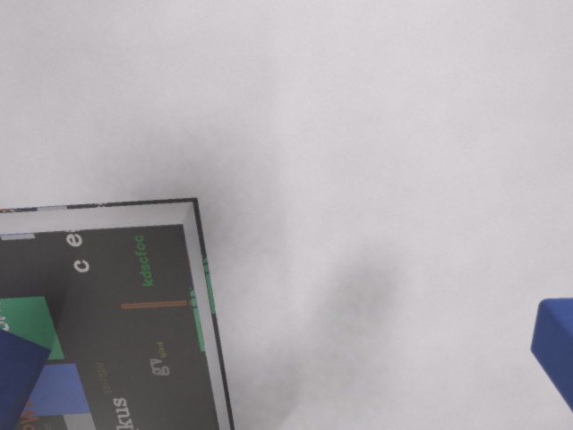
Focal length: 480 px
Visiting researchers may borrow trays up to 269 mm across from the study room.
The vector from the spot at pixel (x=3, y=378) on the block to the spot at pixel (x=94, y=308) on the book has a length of 38 mm.
